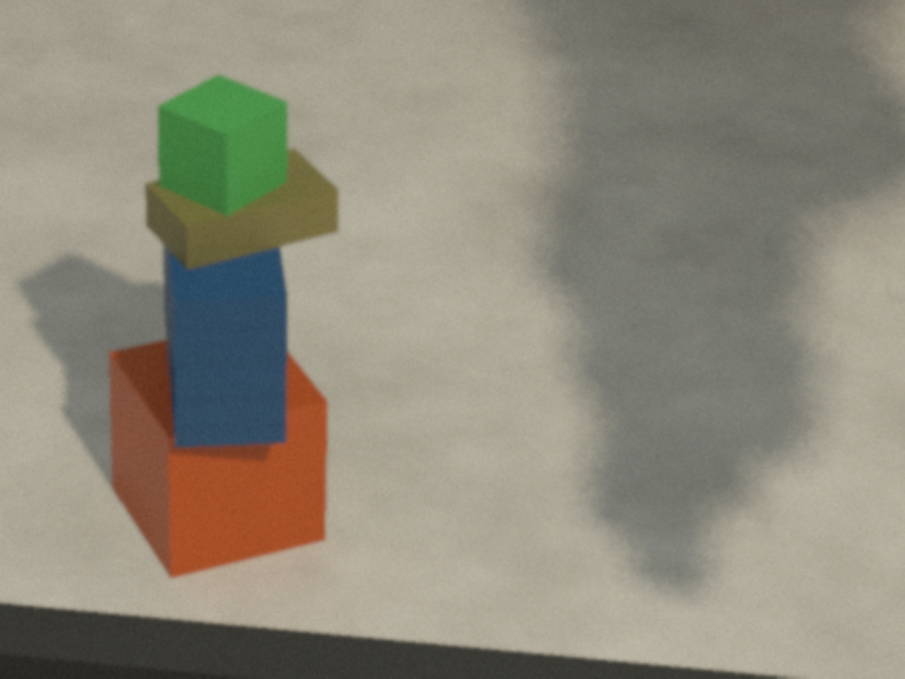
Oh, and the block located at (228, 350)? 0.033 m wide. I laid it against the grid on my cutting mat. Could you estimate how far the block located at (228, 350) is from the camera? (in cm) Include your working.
Physical span ≈ 3.3 cm (given)
Endpoints: (168, 346), (286, 346)
Span in the image = 286 − 168 = 118 px
Focal length ≈ 3040 px
Depth = focal length × physical span ÷ span in the image = 3040 × 3.3 ÷ 118 = 85.0 cm
